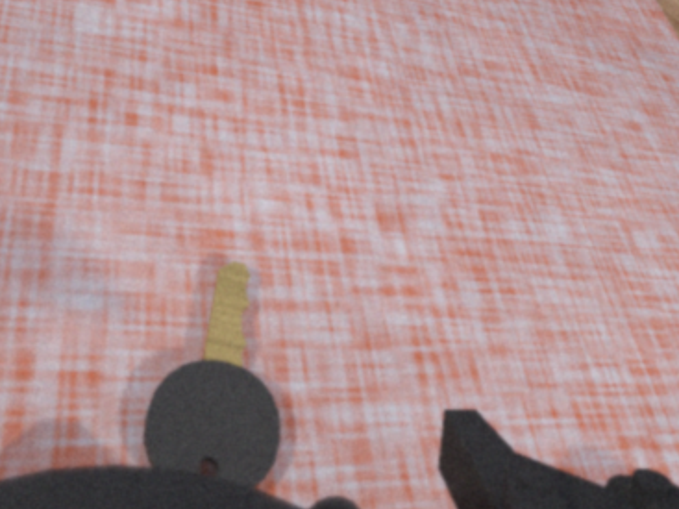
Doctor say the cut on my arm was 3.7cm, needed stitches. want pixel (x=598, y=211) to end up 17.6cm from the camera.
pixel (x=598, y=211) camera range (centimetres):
21.1
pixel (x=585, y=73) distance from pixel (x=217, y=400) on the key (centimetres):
19.7
